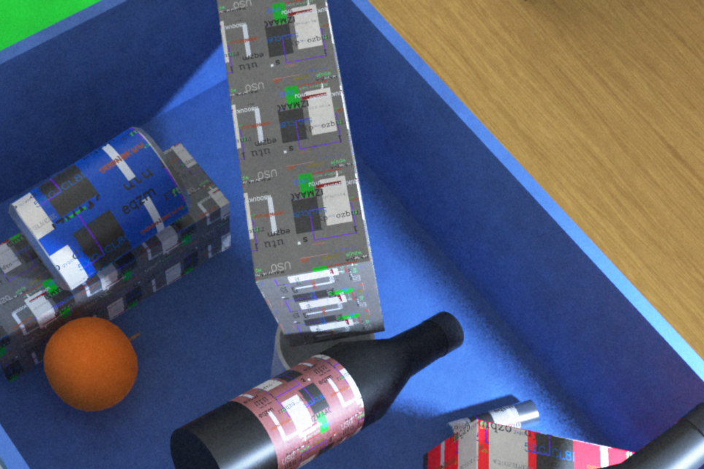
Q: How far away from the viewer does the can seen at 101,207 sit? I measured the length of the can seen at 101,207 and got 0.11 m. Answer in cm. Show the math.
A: True size ≈ 11.0 cm (your figure)
Edges: (35, 250), (168, 161)
Size in the image = √((168 - 35)² + (250 - 161)²) = 160 px
Focal length ≈ 1120 px
Distance from the camera = focal length · true size / size in the image = 1120 · 11.0 / 160 = 77.0 cm
